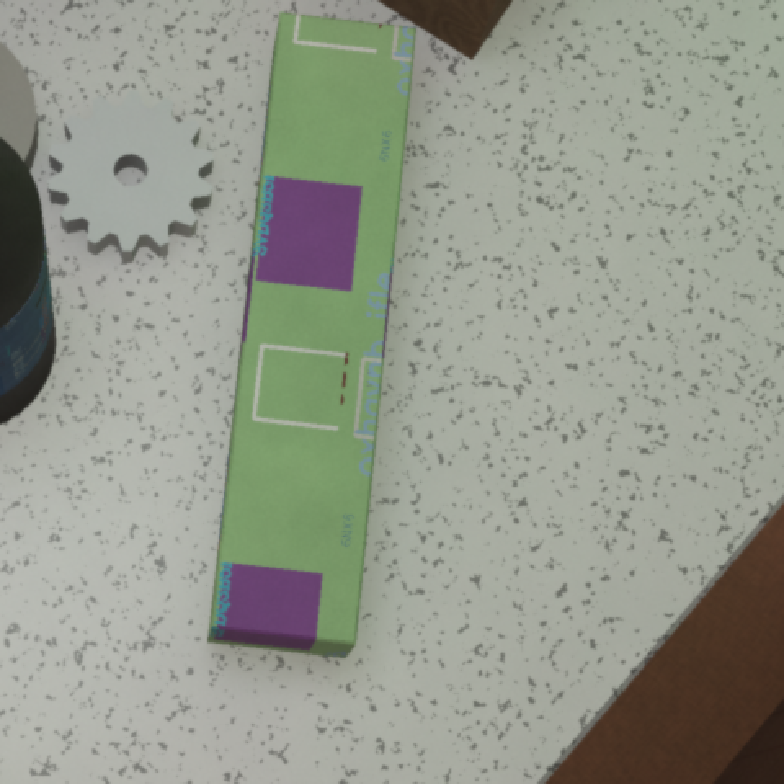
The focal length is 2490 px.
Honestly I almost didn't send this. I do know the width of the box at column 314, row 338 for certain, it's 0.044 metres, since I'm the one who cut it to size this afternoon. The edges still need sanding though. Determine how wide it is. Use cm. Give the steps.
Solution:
Actual size = 4.4 cm (as stated)
Answer: 4.4 cm
